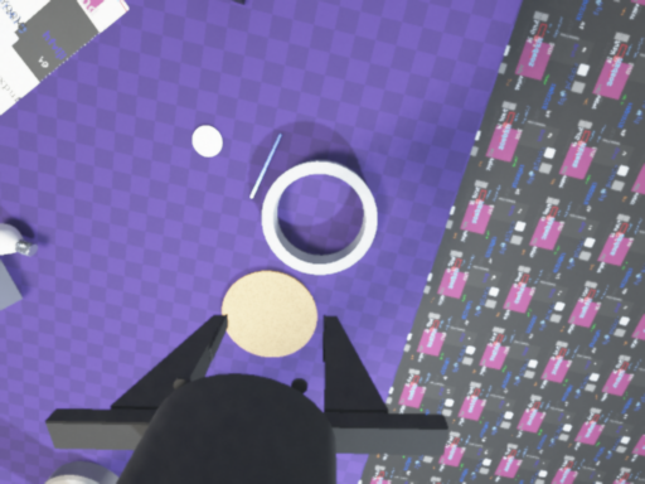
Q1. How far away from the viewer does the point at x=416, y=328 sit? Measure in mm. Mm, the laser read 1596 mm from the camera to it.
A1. 1596 mm.

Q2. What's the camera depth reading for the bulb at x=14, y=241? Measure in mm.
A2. 422 mm.

